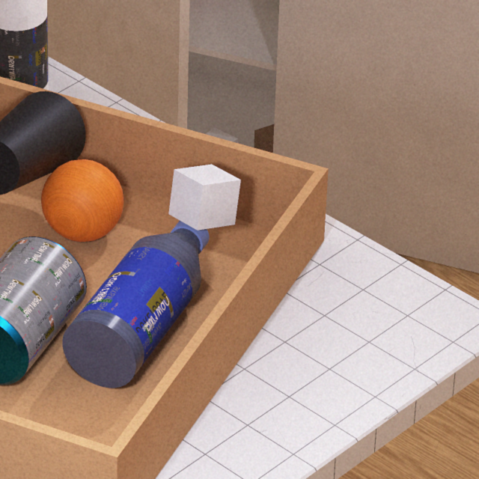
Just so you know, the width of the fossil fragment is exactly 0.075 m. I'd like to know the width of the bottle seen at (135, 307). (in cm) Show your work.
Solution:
Distance ≈ 227.0 cm
Opposite edges: (109, 276), (172, 324)
Size in pixels = √((172 − 109)² + (324 − 276)²) = 79 px
Focal length ≈ 2850 px
Physical size = distance × size in pixels ÷ focal length = 227.0 × 79 ÷ 2850 = 6.3 cm
